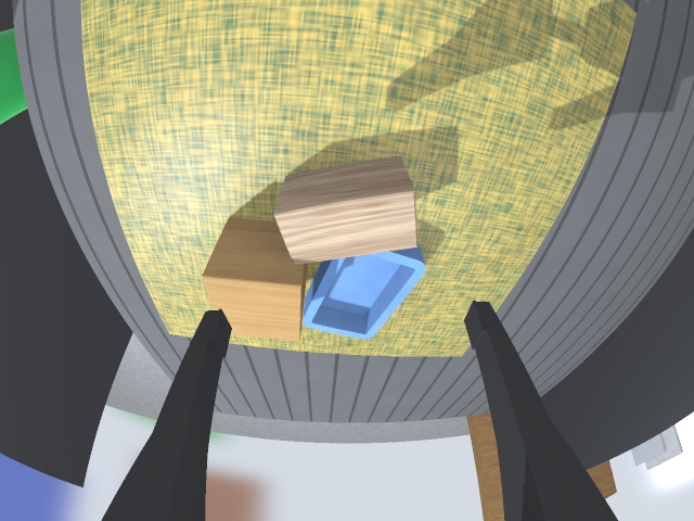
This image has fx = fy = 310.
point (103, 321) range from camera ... 20.3 inches
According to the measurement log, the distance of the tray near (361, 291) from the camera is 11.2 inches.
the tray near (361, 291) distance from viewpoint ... 11.2 inches
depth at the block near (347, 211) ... 6.6 inches
